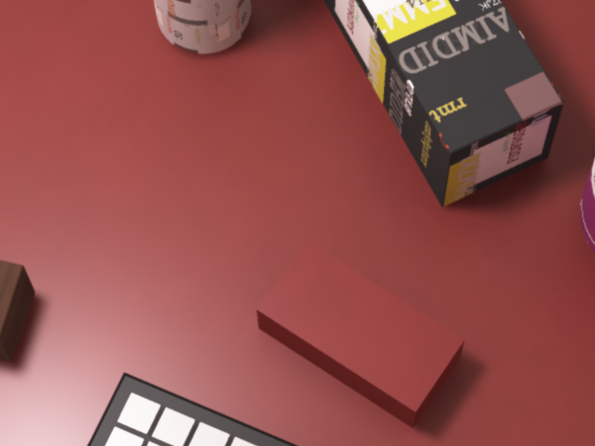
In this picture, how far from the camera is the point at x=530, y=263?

89.8 cm

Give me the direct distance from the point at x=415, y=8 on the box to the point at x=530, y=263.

14.8 cm

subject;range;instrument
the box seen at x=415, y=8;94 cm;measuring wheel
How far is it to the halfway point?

47 cm

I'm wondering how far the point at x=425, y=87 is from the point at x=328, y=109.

9.4 cm

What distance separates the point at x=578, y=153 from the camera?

98.6 cm

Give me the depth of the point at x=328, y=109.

99.9 cm

